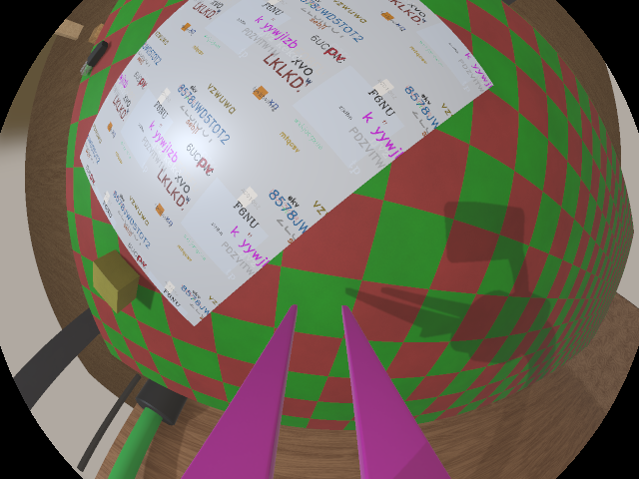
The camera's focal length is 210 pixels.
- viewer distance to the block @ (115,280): 10.6 centimeters.
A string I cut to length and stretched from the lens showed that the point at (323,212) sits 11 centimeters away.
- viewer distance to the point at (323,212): 11 centimeters.
